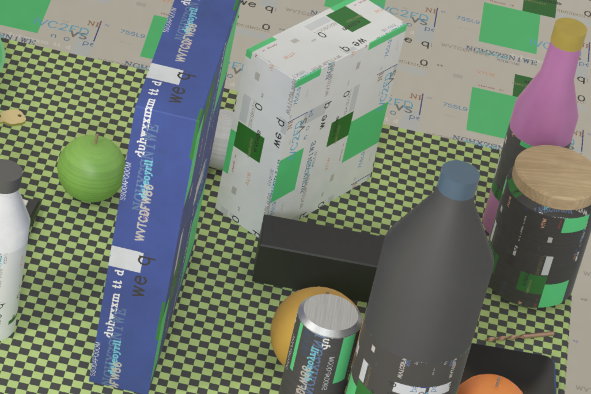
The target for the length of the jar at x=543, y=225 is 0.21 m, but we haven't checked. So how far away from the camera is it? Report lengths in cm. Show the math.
Physical size ≈ 14.9 cm
Endpoints: (520, 305), (565, 148)
Size in the image = √((565 - 520)² + (305 - 148)²) = 163 px
Focal length ≈ 2500 px
Distance from the camera = focal length · physical size / size in the image = 2500 · 14.9 / 163 = 228.5 cm
